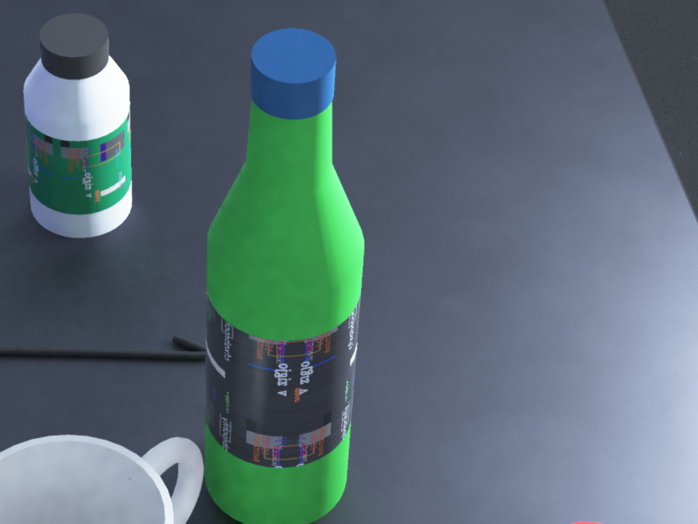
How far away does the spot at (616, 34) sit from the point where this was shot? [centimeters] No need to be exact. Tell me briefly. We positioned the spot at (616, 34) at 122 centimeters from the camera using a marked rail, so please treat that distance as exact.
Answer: Depth: 122 centimeters.
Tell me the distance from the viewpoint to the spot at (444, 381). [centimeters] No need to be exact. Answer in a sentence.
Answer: That's 105 centimeters.
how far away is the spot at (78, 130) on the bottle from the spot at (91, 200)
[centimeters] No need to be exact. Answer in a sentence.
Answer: It comes to 4 centimeters.
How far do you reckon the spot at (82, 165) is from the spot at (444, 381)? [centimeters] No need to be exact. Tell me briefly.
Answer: Straight line: 19 centimeters.
